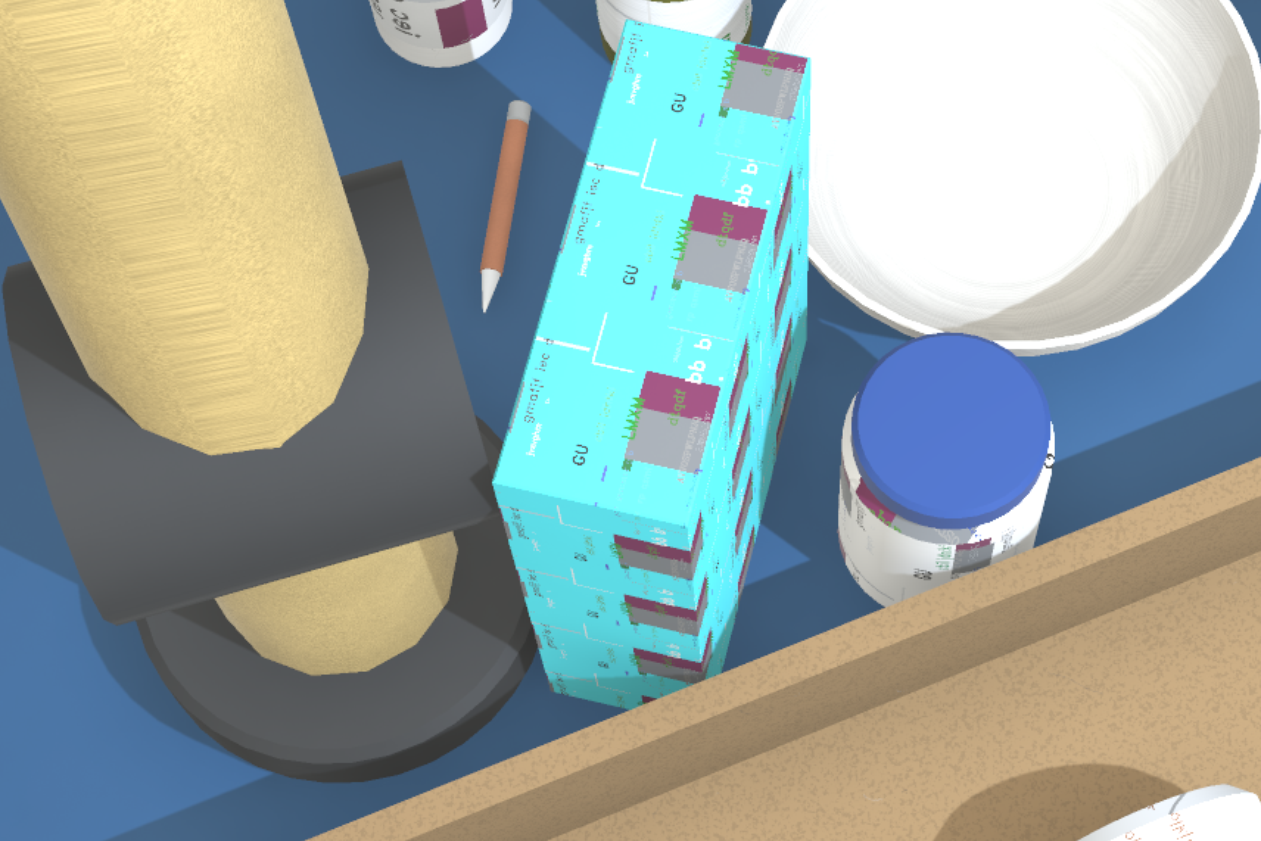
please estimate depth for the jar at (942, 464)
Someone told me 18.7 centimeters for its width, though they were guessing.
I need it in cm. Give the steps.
True size: about 6.9 cm
Edge pixels: (841, 469), (1051, 469)
Size in pixels = 1051 - 841 = 210 px
Focal length: about 2910 px
Distance from the camera = focal length * true size / size in pixels = 2910 * 6.9 / 210 = 95.6 cm
